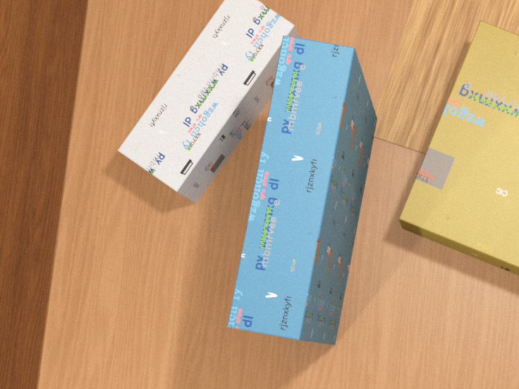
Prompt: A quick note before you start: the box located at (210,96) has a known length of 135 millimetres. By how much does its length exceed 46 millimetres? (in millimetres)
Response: It works out to 89 millimetres.

